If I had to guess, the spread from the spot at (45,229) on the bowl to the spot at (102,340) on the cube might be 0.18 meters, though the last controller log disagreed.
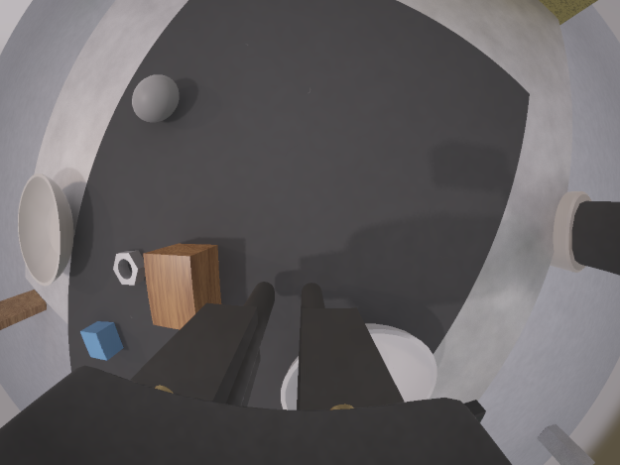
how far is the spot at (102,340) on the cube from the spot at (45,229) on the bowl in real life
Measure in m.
Around 0.147 meters
